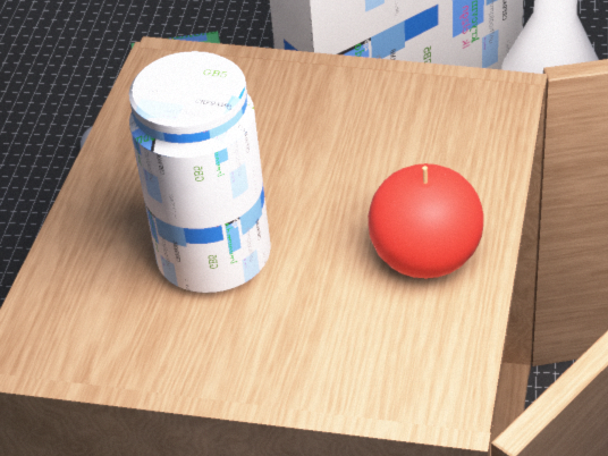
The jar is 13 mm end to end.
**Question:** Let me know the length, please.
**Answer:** That 13 mm doesn't fit this picture. I'd estimate 13.3 cm.

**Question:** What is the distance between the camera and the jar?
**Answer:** 72.1 cm

